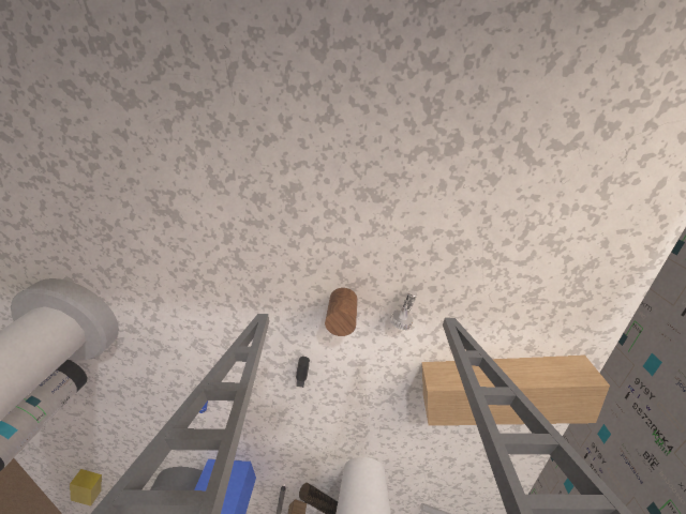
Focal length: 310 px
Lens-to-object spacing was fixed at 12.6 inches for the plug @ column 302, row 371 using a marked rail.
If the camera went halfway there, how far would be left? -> 6.3 inches
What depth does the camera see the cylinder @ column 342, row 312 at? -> around 9.9 inches
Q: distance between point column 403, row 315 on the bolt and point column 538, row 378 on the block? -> around 5.5 inches
